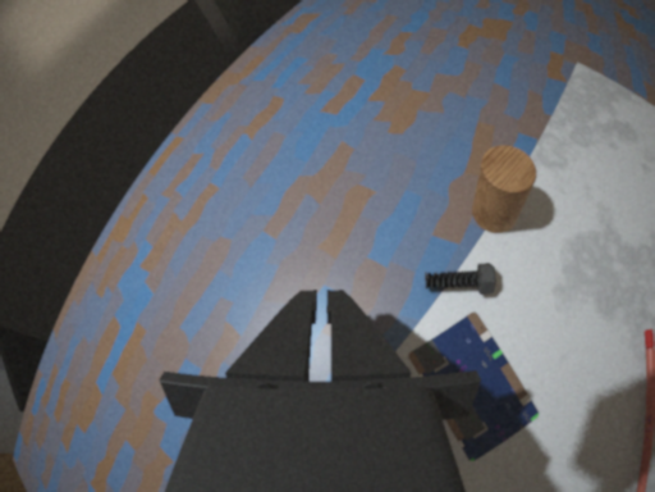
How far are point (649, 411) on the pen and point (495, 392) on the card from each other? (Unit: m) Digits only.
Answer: 0.13
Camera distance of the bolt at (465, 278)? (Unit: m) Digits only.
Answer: 0.19
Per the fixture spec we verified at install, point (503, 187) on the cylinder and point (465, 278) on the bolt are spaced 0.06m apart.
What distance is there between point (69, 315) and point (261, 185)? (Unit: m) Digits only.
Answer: 0.28
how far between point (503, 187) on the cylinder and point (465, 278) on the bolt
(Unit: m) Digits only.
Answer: 0.06
